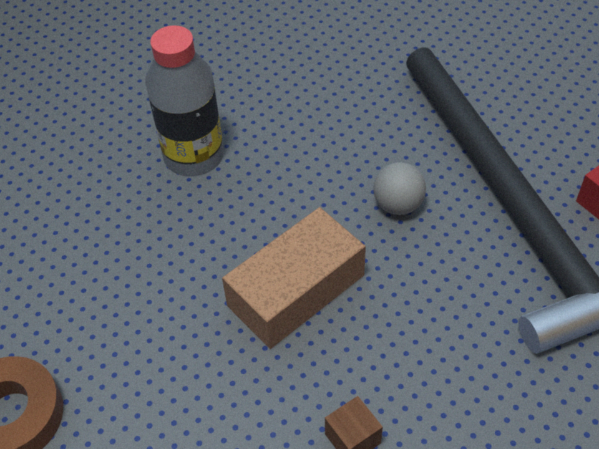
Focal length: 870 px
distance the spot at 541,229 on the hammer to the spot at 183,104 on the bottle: 276 millimeters.
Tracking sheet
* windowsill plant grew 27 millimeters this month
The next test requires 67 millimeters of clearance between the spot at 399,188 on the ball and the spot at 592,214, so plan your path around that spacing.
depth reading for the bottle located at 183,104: 634 millimeters.
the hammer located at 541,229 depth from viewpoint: 627 millimeters.
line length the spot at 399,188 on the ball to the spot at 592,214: 153 millimeters.
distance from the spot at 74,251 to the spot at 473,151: 318 millimeters.
